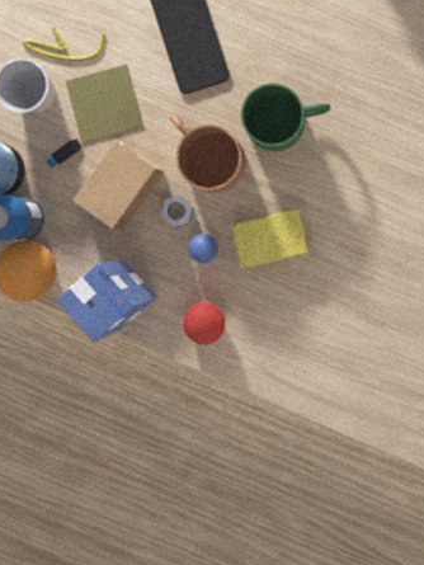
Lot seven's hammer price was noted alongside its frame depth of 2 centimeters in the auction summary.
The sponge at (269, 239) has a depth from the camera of 153 centimeters.
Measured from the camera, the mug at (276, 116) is 155 centimeters away.
